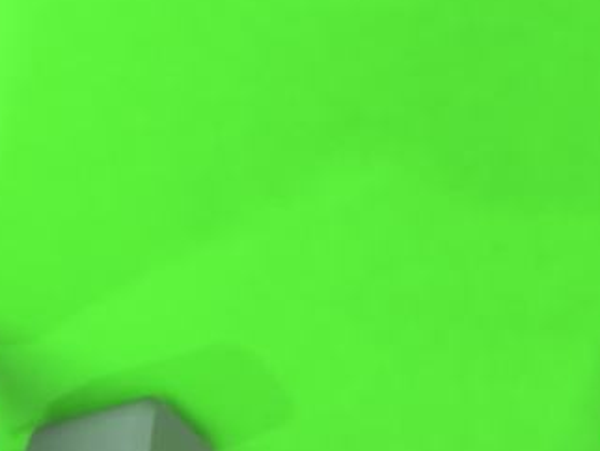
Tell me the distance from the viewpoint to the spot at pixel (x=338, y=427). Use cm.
About 15.2 cm
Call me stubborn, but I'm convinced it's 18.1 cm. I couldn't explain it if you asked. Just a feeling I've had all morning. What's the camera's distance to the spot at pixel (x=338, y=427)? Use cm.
About 15.2 cm
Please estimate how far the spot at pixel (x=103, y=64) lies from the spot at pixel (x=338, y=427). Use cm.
About 8.5 cm
